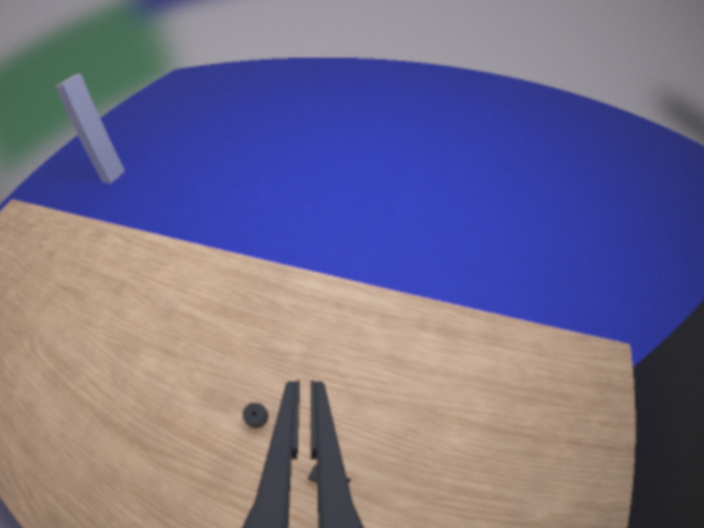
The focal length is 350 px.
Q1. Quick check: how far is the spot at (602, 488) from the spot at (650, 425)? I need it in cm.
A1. 18.5 centimetres.

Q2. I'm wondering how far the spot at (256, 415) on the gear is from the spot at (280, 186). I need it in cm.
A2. 188.3 centimetres.

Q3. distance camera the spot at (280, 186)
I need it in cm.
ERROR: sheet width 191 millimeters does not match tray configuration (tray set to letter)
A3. 212.1 centimetres.

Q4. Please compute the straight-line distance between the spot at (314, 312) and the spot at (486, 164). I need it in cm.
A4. 212.9 centimetres.

